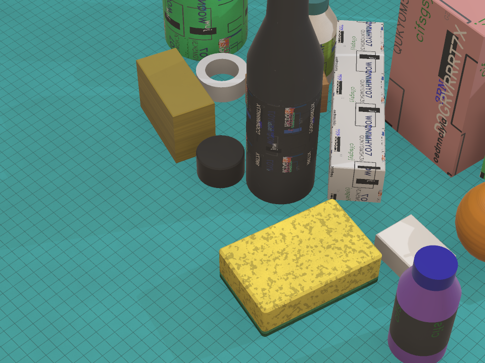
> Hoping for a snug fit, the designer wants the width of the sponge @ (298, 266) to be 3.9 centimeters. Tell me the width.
Approx. 7.6 centimeters.
